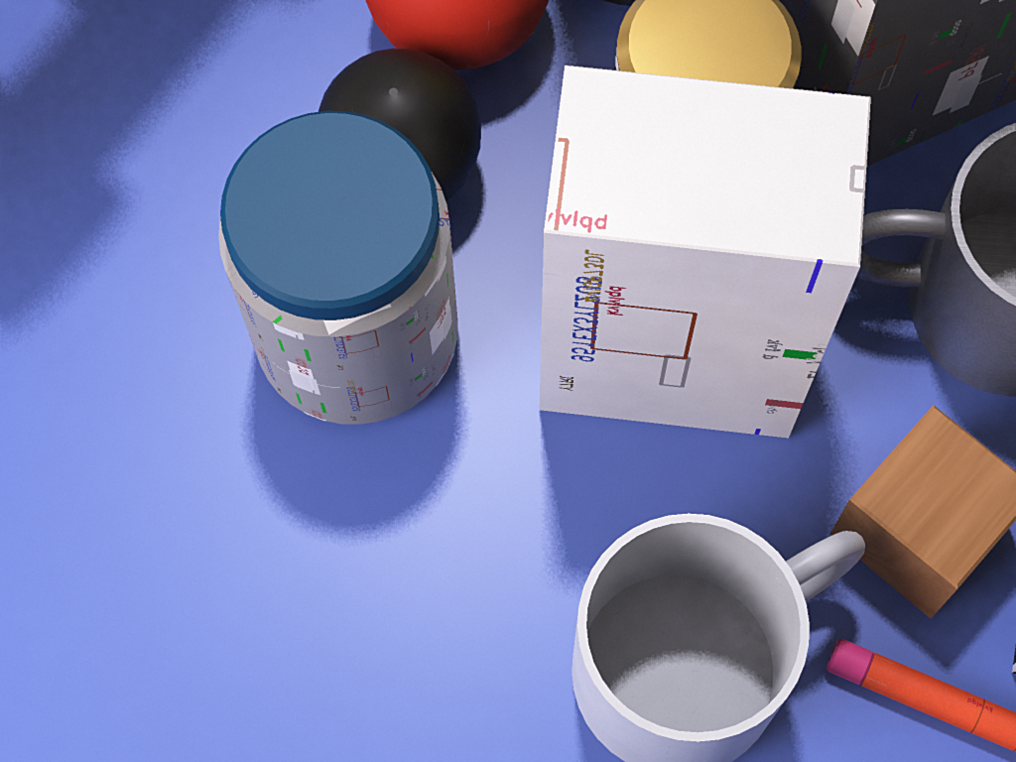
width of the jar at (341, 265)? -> 7.9 cm
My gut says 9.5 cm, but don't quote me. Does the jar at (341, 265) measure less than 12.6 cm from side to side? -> yes
